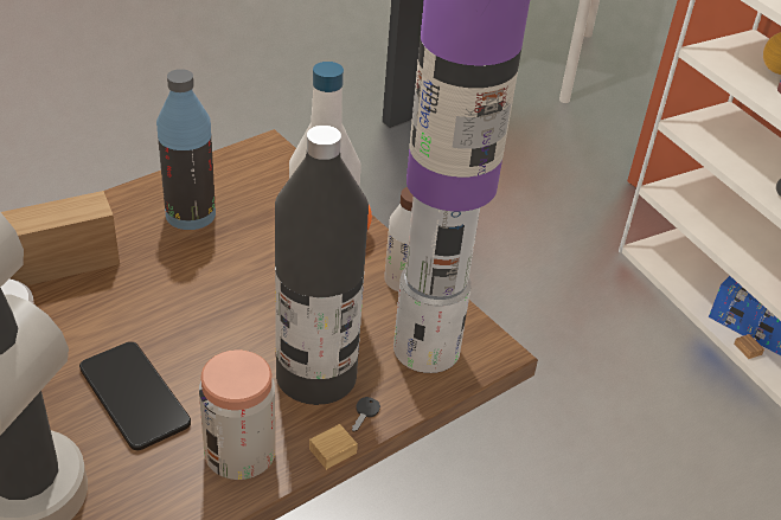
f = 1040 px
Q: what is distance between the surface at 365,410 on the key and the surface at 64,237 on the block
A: I get 40.4 cm.
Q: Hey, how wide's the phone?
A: Around 6.7 cm across.
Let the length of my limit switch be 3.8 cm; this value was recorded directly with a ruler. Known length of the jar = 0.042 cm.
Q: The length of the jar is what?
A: 0.042 cm can't be right. It looks like about 12.9 cm.
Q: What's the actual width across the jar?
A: Approximately 6.7 cm.
